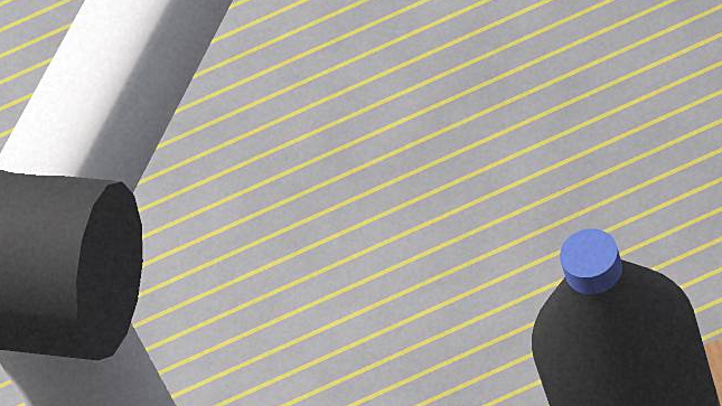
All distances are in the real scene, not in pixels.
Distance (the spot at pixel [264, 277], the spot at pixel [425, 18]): 0.21 meters
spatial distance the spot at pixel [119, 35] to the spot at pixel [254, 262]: 0.84 meters
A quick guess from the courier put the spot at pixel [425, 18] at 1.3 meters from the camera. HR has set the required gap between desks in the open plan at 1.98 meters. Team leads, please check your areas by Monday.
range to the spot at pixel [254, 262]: 2.79 meters
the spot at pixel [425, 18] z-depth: 2.86 meters
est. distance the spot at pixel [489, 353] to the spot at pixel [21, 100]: 0.37 meters
